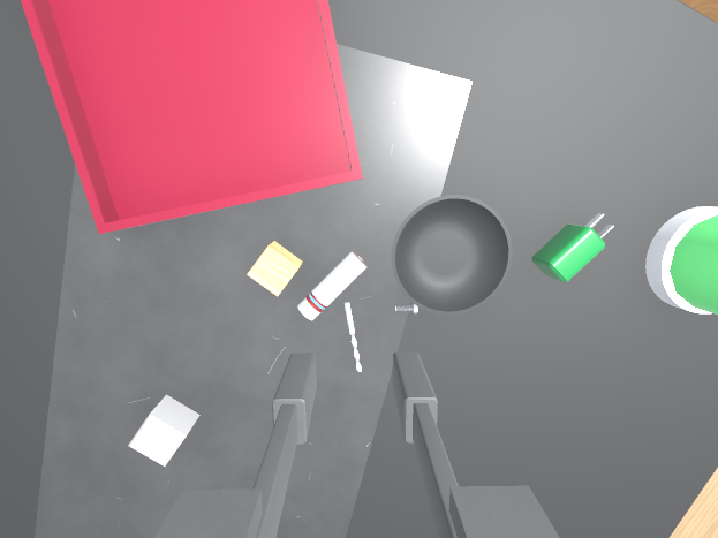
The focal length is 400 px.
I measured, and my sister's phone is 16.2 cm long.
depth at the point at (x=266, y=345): 35.2 cm
